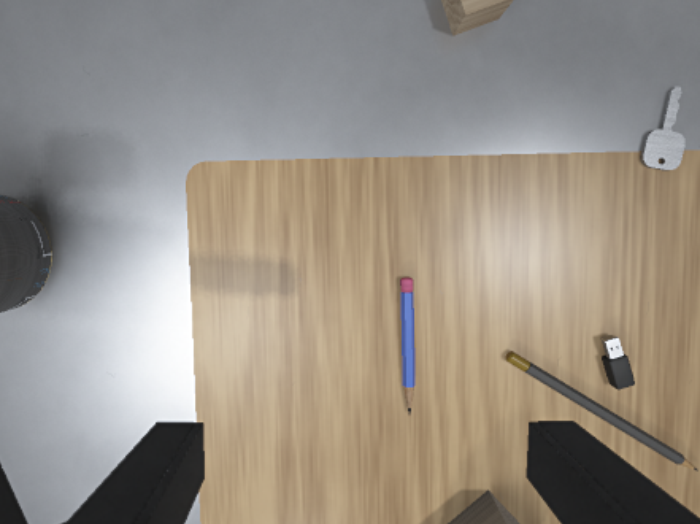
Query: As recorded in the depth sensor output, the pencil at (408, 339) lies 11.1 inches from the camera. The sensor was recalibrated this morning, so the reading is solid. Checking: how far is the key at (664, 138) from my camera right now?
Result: The camera is 10.9 inches from the key at (664, 138).
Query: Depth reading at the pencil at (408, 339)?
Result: According to the information above, 11.1 inches.
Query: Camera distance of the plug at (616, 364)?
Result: The camera is 11.1 inches from the plug at (616, 364).
